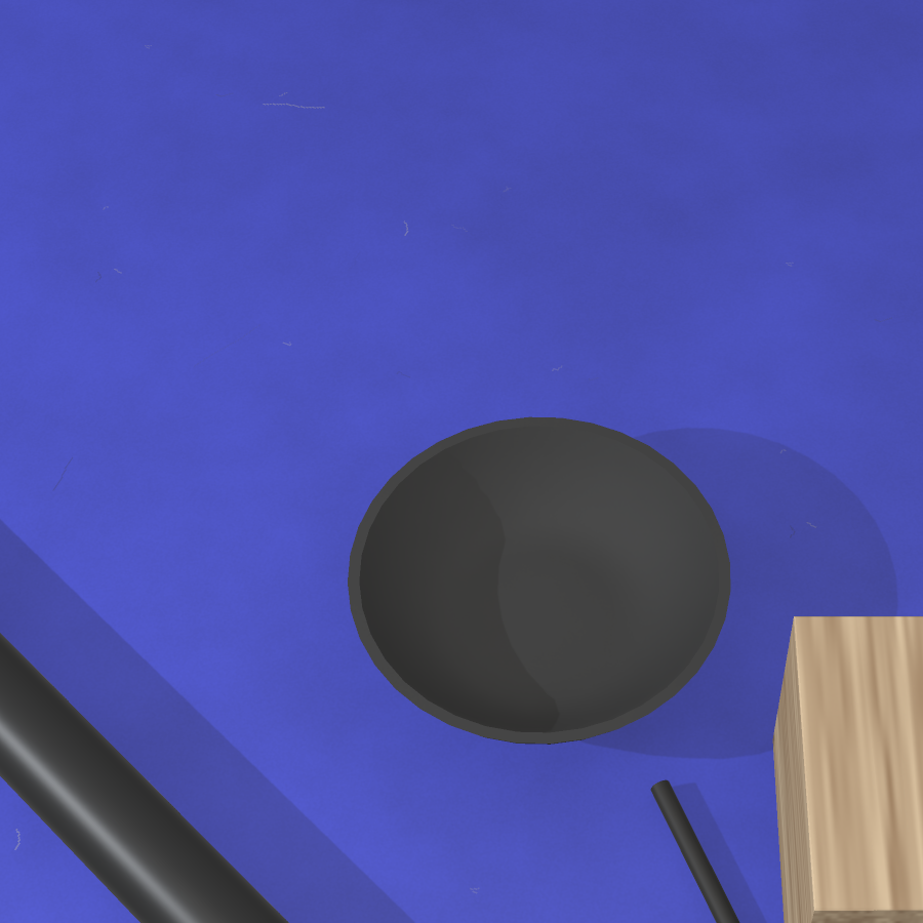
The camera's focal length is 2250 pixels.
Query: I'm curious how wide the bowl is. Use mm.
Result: 97
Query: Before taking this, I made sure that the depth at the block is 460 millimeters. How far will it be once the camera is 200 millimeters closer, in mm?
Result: 260
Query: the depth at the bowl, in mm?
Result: 549
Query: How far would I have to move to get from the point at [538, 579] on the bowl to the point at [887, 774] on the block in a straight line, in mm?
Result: 120
